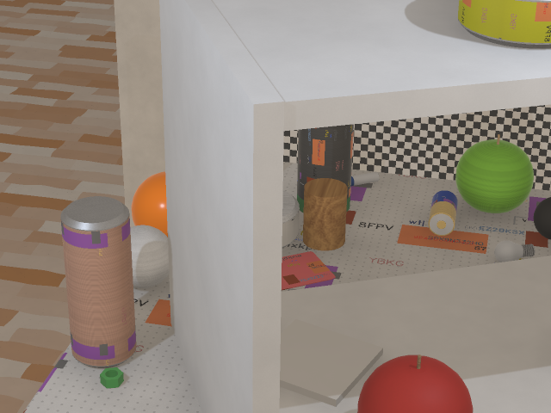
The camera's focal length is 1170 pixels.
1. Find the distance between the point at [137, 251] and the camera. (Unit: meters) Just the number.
1.028
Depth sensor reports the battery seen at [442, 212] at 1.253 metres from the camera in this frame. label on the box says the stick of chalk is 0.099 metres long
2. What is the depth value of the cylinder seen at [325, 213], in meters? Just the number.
1.214
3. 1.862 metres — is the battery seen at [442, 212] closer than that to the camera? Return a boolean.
True
